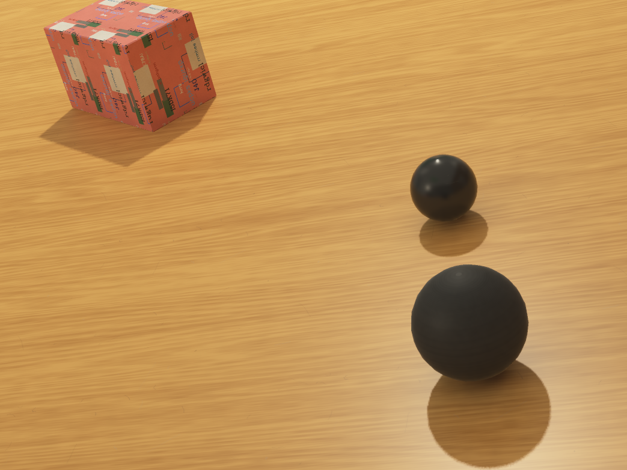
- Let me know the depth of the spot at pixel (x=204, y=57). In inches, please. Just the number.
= 40.2
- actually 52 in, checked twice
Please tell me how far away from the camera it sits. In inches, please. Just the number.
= 52
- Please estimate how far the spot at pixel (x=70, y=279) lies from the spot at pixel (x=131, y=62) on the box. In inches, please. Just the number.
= 10.8
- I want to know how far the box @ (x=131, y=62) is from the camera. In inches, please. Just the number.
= 49.8
